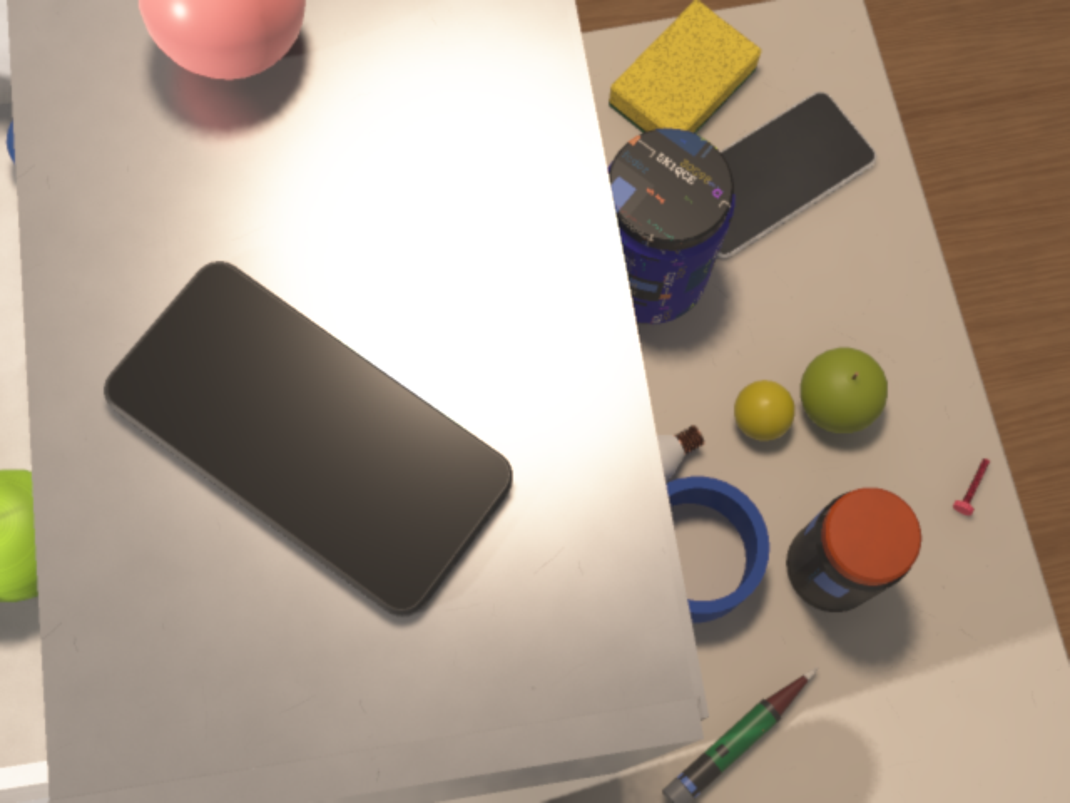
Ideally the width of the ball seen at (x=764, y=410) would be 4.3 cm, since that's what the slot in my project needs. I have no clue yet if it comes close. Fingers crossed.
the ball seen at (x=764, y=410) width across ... 4.1 cm
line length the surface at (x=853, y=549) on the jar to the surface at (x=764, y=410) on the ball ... 14 cm
